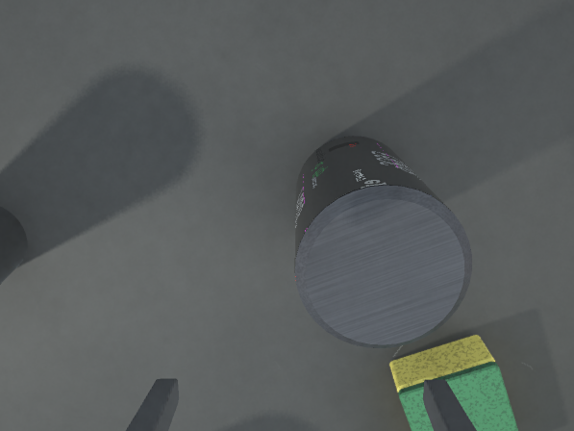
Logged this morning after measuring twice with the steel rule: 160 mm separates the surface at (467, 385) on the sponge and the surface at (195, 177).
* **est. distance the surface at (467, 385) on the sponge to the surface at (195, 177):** 160 mm.
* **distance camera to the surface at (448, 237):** 148 mm.
